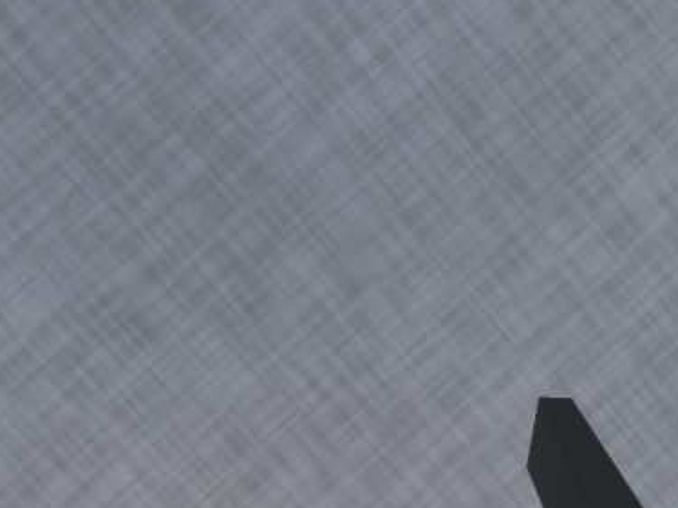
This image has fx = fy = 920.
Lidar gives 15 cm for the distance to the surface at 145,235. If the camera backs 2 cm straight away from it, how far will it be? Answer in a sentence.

It works out to 17 cm.

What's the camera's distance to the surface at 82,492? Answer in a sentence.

The distance between the lens and the surface at 82,492 is 15.2 cm.

